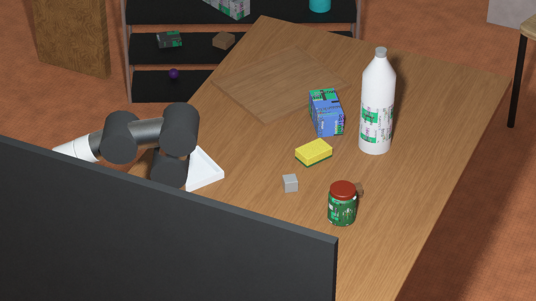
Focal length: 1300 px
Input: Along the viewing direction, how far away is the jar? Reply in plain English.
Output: Around 321cm.
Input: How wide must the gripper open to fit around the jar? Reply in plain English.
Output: 7cm wide.
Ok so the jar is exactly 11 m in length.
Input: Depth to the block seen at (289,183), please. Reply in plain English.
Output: It's about 335cm away.
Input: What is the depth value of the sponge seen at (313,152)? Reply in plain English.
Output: About 345cm from the camera.
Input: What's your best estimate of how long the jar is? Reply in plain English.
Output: I think there's been a mix-up: it looks like 11cm, not 11 m.
